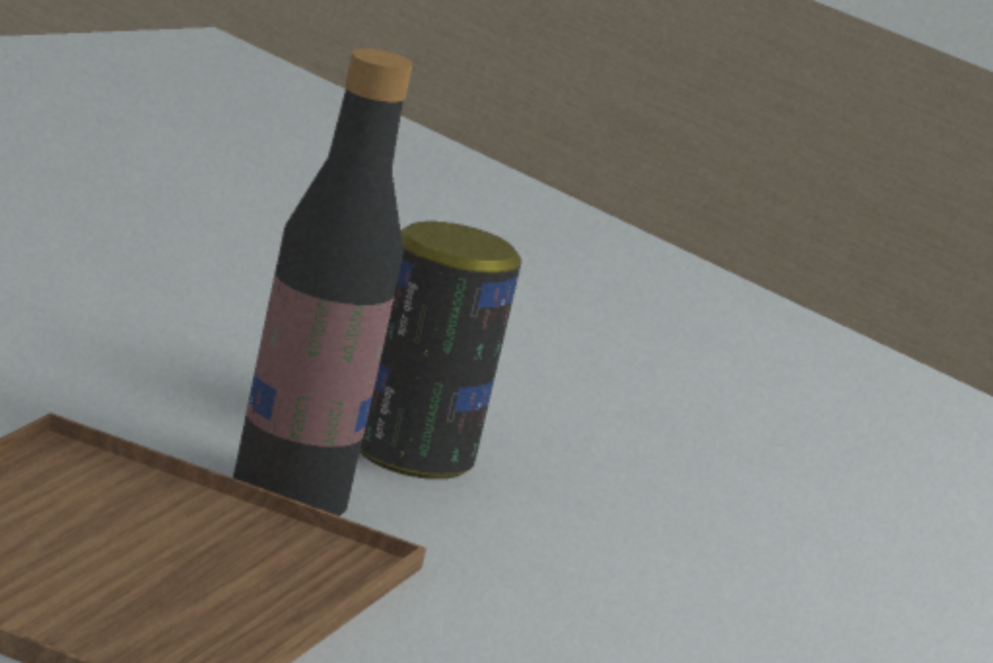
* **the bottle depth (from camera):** 1.74 m
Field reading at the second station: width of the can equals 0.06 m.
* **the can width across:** 0.06 m
